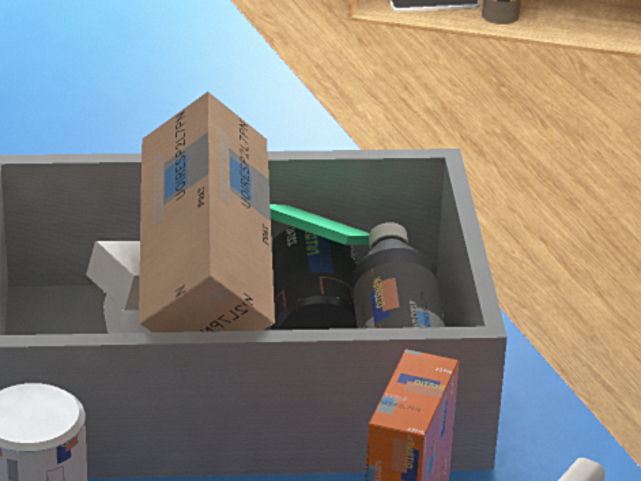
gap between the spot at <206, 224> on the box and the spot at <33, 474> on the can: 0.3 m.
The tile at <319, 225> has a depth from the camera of 2.2 m.
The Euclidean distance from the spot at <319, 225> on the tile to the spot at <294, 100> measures 0.6 m.
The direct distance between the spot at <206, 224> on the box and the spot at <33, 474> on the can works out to 0.3 m.
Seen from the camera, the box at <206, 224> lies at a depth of 2.1 m.
